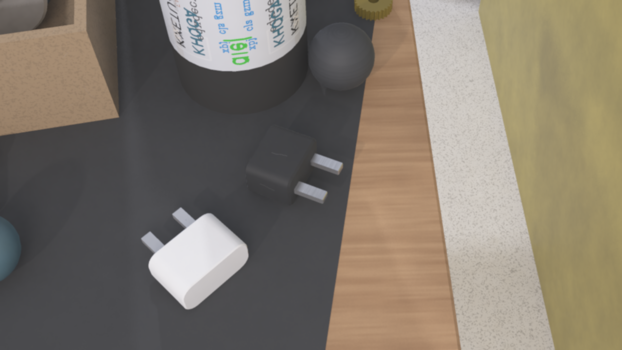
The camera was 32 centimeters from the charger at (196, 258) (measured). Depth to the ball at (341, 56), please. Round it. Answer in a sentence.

That's 37 centimeters.

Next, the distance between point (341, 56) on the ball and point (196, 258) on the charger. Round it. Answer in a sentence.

I get 13 centimeters.

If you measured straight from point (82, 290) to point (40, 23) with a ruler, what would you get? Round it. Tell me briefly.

17 centimeters

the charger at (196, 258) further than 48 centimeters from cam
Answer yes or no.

No

